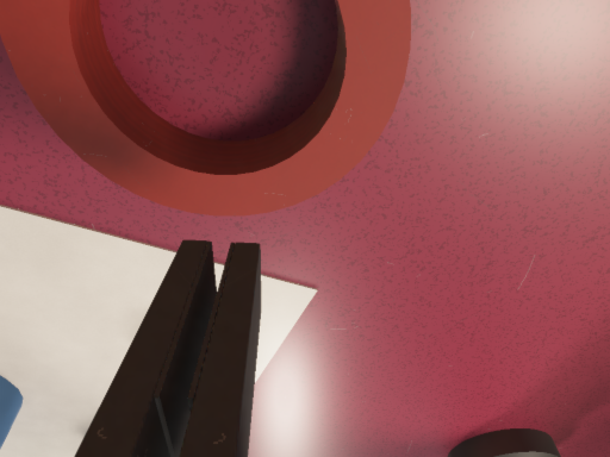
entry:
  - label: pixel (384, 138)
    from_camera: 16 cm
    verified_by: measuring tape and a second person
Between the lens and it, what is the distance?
16 cm

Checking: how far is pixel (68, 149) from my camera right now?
15.7 cm

